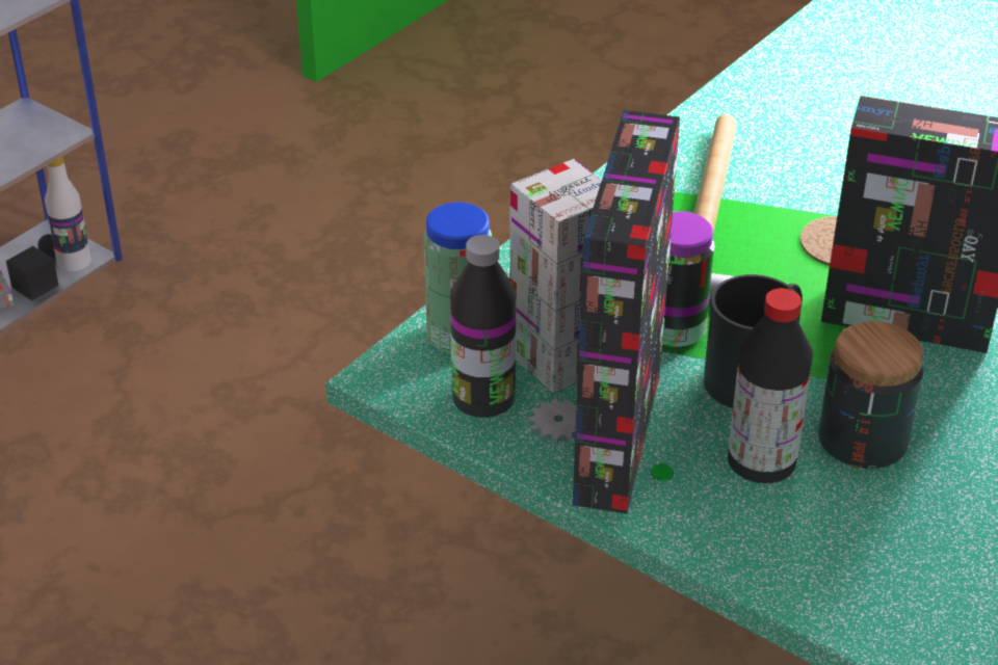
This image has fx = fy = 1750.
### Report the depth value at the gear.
1.64 meters

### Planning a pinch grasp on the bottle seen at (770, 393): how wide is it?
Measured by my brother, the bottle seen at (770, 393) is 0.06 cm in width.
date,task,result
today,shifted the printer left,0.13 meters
About 0.06 meters, going by the photo. Is 0.06 cm a typo?

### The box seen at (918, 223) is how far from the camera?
1.66 meters

